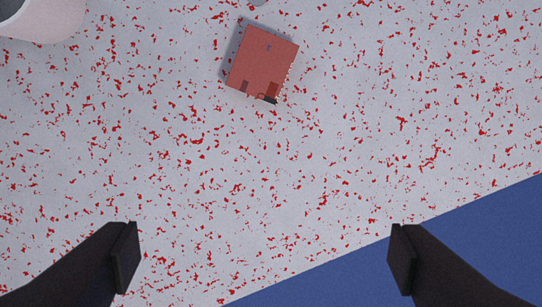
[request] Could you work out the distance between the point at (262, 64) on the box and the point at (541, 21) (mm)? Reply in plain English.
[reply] Straight line: 310 mm.
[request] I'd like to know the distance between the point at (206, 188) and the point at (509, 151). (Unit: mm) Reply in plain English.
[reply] I'd say 345 mm.
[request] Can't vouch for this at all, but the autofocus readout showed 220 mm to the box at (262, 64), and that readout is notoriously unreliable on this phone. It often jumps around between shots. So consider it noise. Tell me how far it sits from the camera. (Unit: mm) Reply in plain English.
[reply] I'd estimate 385 mm.
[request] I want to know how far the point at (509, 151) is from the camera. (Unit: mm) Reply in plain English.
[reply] It's about 453 mm away.
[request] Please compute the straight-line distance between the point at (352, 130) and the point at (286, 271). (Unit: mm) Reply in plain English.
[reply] roughly 175 mm
